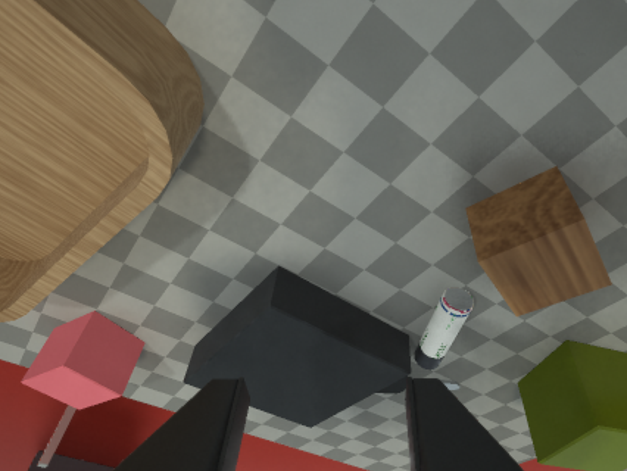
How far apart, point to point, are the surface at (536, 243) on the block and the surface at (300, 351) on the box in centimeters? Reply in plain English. It's about 11.2 centimetres.
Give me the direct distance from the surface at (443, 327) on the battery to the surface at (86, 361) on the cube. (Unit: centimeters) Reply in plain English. Roughly 16.7 centimetres in a straight line.
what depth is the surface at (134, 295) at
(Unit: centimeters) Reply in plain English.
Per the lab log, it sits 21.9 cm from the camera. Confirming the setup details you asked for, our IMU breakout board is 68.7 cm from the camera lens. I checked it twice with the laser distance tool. The camera is 21.9 centimetres from the surface at (134, 295).
